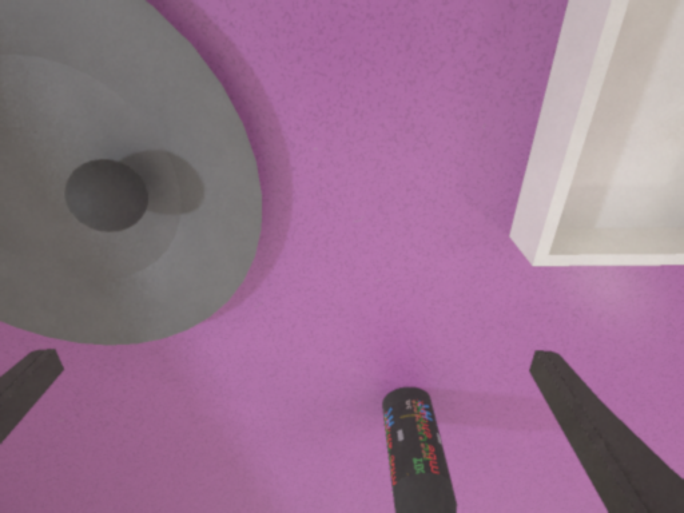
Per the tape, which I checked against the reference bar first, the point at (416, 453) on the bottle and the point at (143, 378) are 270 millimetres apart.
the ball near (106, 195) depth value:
242 millimetres.
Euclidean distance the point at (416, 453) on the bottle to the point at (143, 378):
270 millimetres.
